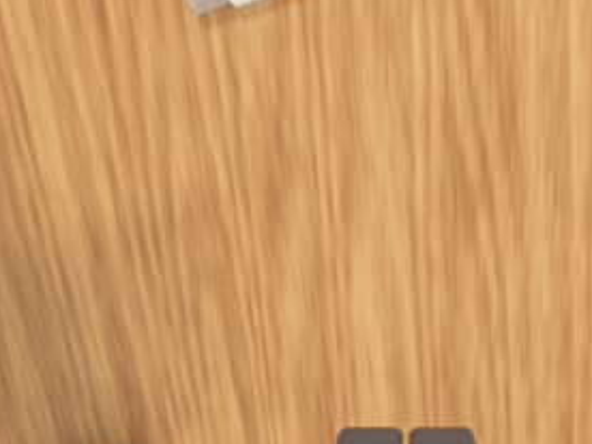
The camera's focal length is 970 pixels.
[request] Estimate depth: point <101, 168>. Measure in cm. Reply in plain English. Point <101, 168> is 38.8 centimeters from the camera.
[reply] Point <101, 168> has a depth from the camera of 38.8 centimeters.
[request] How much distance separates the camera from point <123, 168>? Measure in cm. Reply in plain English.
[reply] The range from the camera to point <123, 168> is 38.7 centimeters.
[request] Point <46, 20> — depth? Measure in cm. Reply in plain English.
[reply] Point <46, 20> has a depth from the camera of 36.4 centimeters.
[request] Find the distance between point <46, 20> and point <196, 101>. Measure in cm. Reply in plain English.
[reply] The distance from point <46, 20> to point <196, 101> is 6 centimeters.
